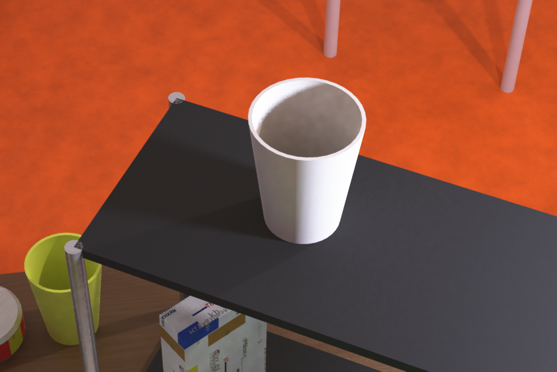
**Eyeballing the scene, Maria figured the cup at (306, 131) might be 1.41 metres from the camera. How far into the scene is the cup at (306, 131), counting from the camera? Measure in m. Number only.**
1.04

